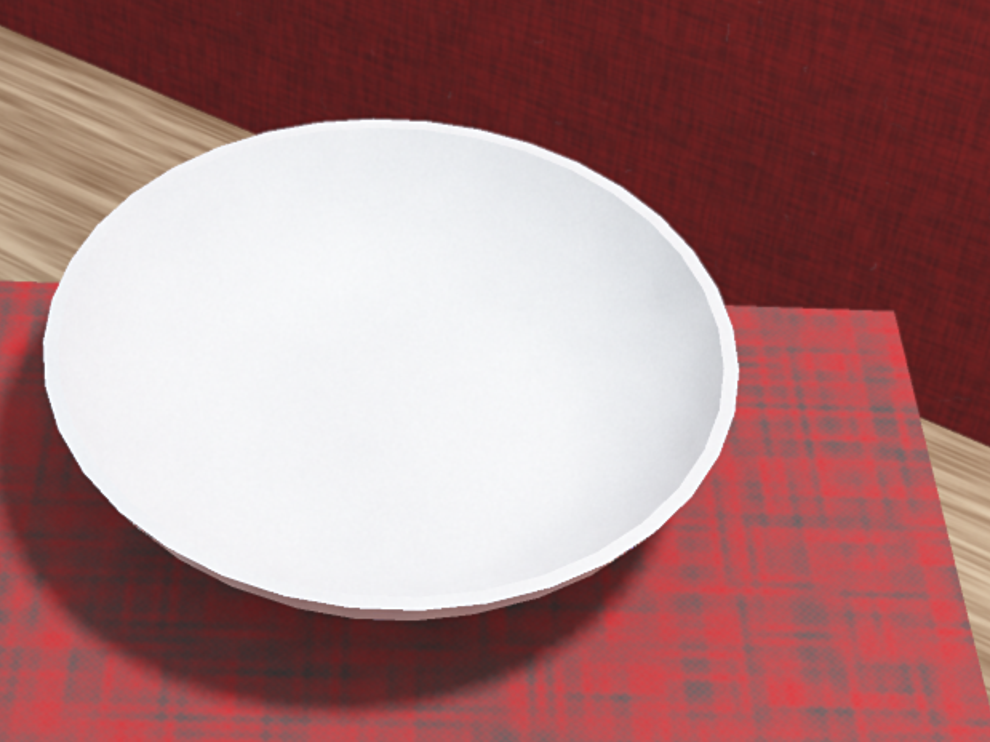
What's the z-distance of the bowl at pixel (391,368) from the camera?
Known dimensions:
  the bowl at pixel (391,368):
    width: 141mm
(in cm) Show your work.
Physical span = 14.1 cm (your figure)
Edge pixels: (45, 370), (738, 370)
Span in the image = 738 - 45 = 693 px
Focal length ≈ 2060 px
Distance from the camera = focal length · physical span / span in the image = 2060 · 14.1 / 693 = 41.9 cm
